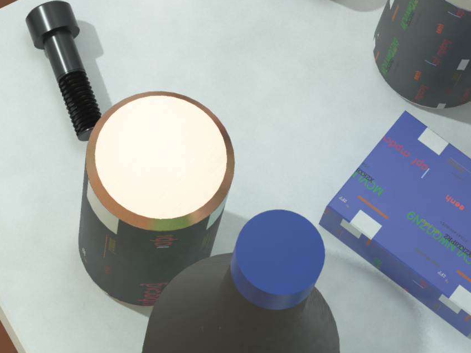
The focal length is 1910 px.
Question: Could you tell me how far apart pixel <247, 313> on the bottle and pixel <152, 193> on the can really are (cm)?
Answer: 17.9 cm

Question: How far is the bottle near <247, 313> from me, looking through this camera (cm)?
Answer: 66 cm

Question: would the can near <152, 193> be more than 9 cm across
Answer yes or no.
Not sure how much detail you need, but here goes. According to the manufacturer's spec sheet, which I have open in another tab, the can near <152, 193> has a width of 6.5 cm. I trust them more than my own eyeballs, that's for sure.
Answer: No

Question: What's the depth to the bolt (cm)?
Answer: 96.9 cm

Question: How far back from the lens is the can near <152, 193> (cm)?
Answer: 83.6 cm

